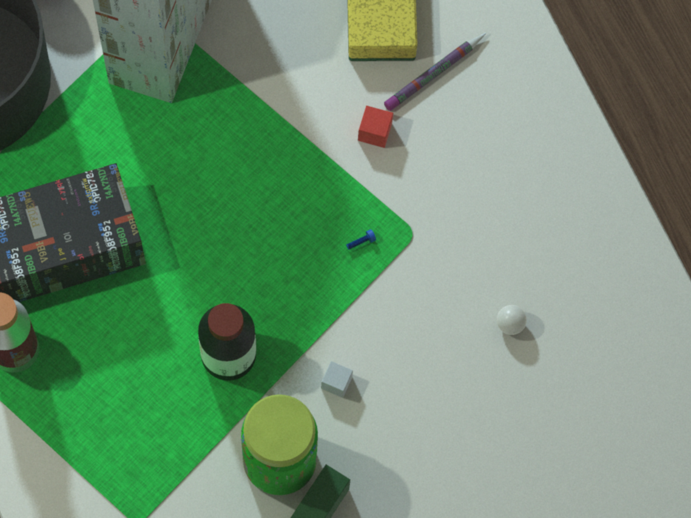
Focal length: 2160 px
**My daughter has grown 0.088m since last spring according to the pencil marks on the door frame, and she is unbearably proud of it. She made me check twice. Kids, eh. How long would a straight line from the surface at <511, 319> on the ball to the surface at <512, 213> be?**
0.12m

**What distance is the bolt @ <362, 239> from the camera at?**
1.98m

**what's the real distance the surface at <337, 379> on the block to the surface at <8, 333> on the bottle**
0.29m

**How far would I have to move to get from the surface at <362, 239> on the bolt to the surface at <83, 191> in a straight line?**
0.26m

